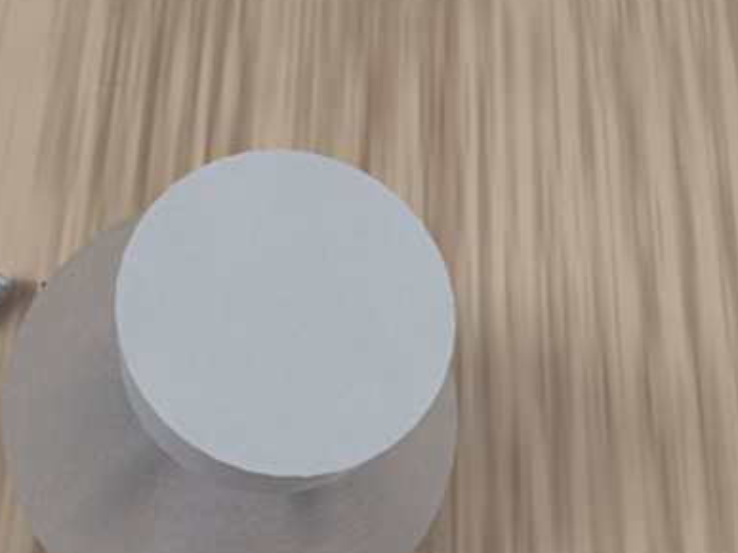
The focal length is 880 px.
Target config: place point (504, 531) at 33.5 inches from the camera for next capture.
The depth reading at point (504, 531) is 8.3 inches.
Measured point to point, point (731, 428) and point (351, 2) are 6.2 inches apart.
